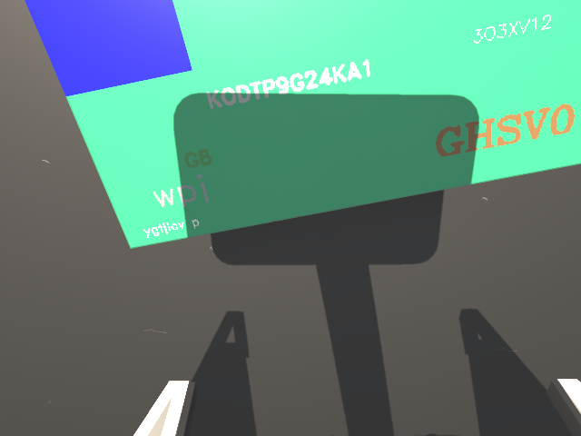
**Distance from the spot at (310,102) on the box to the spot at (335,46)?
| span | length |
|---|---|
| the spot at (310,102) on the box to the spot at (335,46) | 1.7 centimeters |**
1.7 centimeters

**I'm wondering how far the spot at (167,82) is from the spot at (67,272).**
approximately 11.7 centimeters

